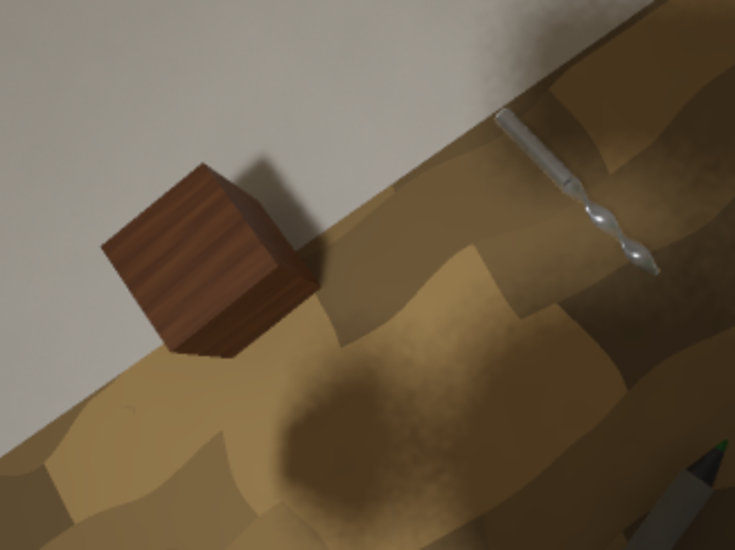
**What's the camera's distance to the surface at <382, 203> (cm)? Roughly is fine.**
18cm

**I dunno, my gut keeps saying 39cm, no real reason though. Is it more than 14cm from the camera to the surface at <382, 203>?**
Yes

